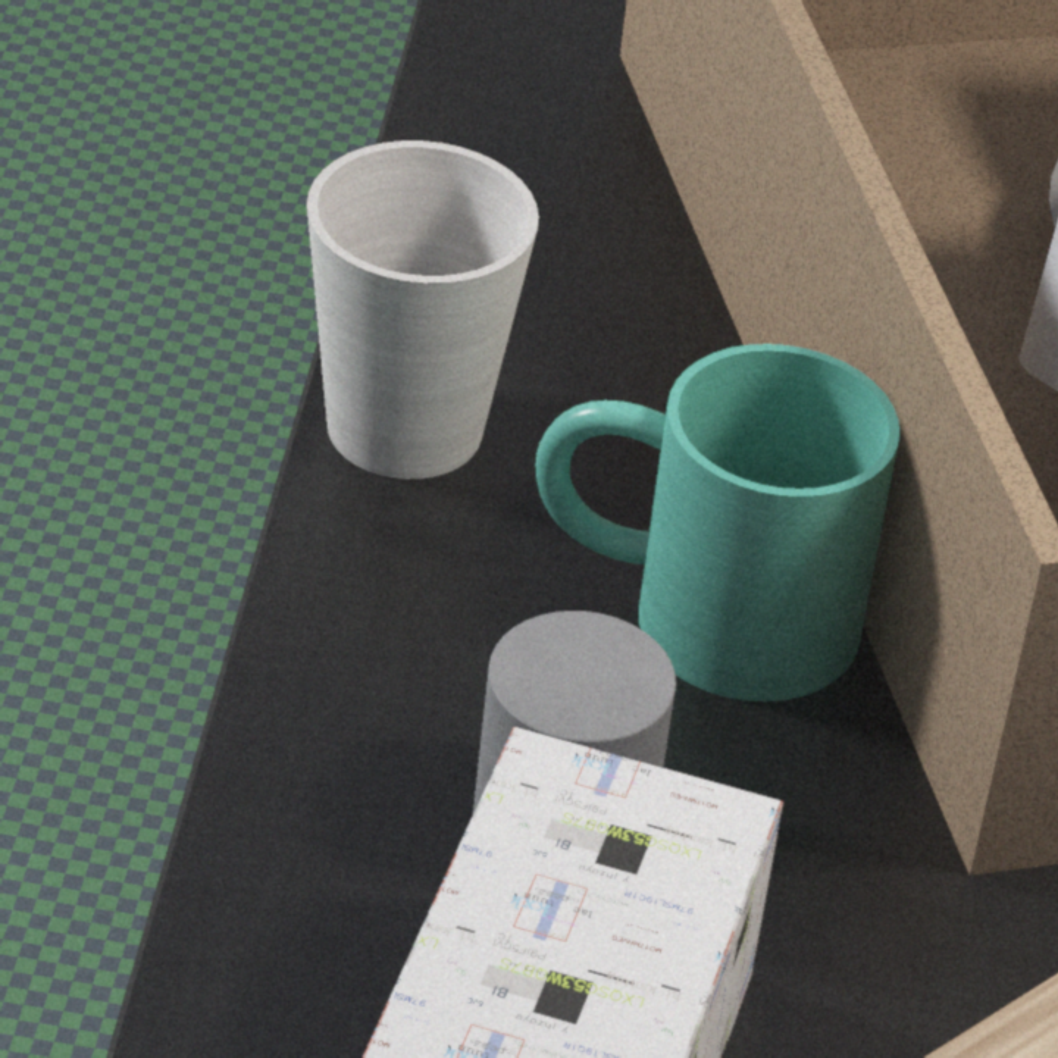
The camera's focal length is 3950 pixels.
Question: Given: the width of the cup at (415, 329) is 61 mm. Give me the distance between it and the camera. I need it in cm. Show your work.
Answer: Actual span ≈ 6.1 cm (given)
Endpoints: (317, 318), (518, 299)
Span in pixels = √((518 - 317)² + (318 - 299)²) = 202 px
Distance = focal length × actual span / span in pixels = 3950 × 6.1 / 202 = 119.3 cm
